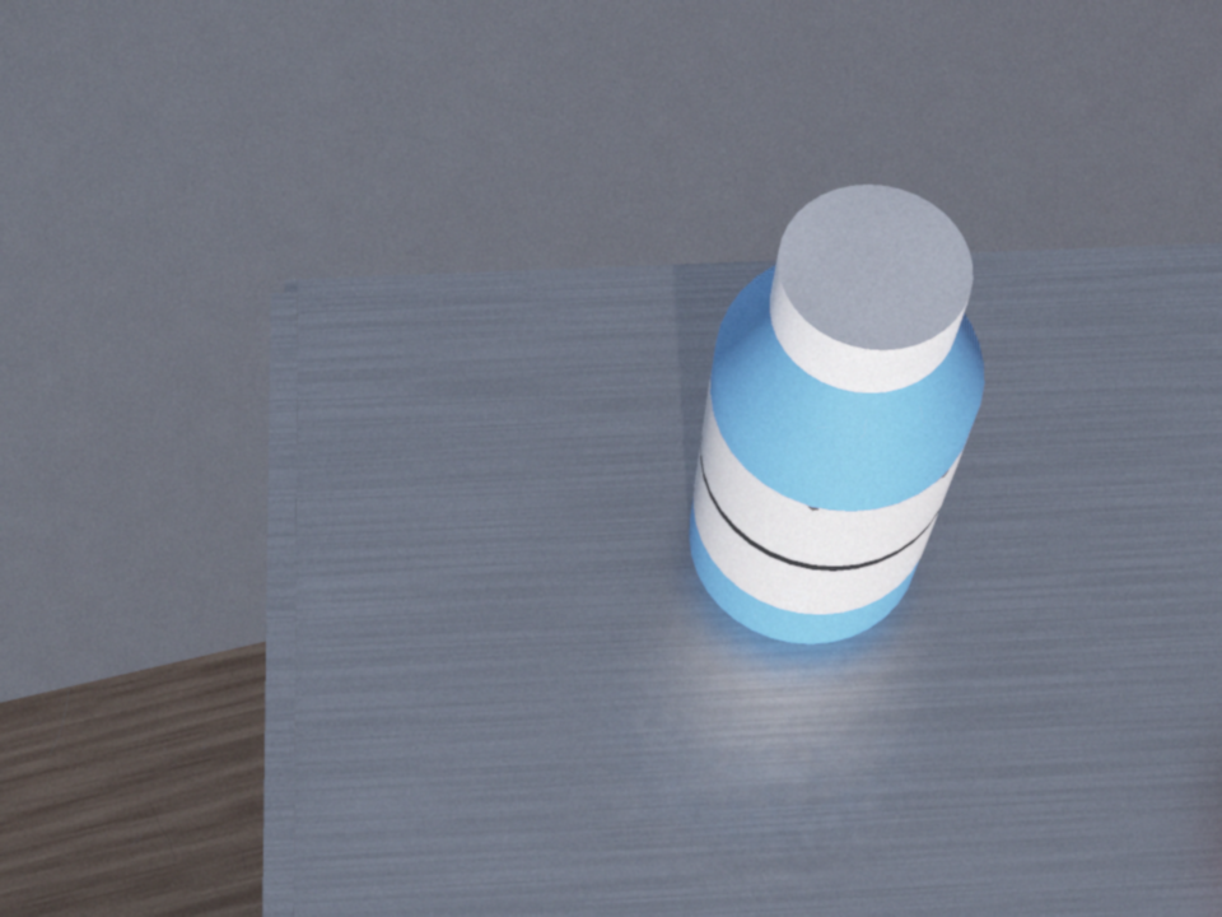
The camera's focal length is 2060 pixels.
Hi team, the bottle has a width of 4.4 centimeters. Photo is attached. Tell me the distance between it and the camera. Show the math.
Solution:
Actual span = 4.4 cm (given)
Opposite edges: (713, 365), (957, 460)
Apparent span = √((957 - 713)² + (460 - 365)²) = 262 px
Depth = focal length × actual span / apparent span = 2060 × 4.4 / 262 = 34.6 cm
